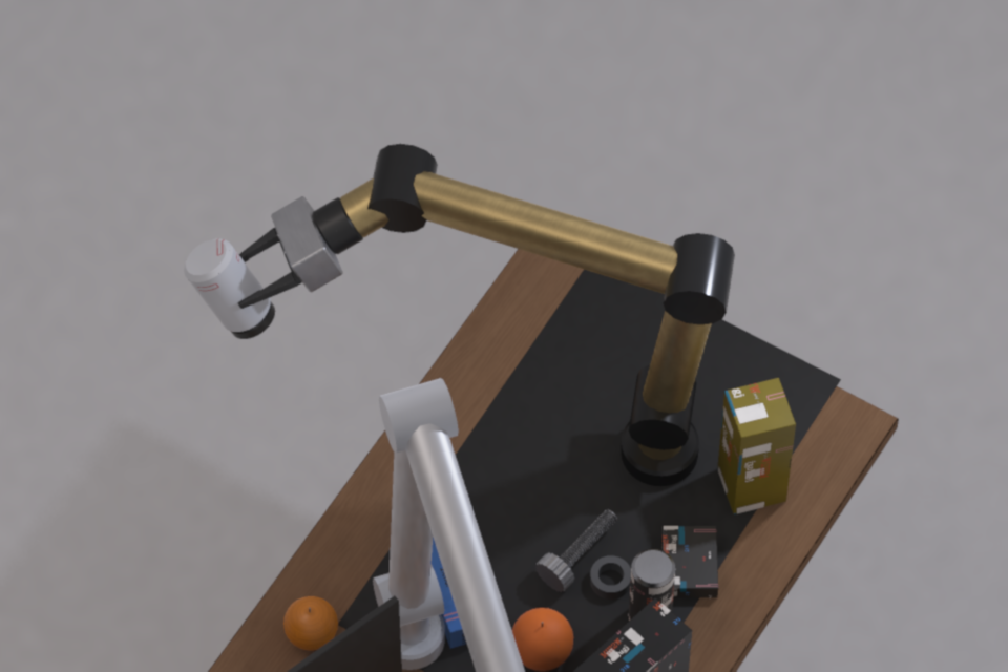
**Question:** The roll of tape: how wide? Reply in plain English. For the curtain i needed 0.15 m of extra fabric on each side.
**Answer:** The true width of the roll of tape is 0.05 m.

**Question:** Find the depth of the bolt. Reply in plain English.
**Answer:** The distance between the lens and the bolt is 5.11 m.

